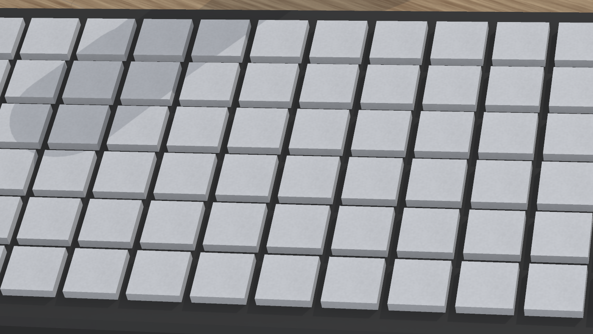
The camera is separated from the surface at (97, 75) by 67.3 cm.
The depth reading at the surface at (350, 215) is 61.8 cm.
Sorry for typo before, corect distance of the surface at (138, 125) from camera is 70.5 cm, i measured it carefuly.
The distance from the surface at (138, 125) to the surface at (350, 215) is 8.5 cm.
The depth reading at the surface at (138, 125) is 70.5 cm.
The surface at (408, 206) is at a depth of 66.8 cm.
